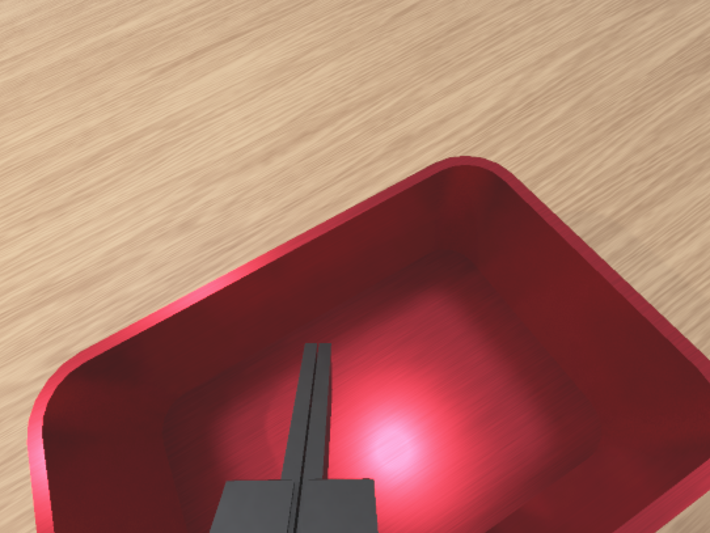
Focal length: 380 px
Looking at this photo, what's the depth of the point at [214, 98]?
316 millimetres

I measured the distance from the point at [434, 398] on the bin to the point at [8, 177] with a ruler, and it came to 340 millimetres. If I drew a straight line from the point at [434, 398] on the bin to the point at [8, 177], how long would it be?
340 millimetres

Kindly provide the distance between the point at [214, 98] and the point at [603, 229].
287 millimetres

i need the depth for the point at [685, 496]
96 millimetres

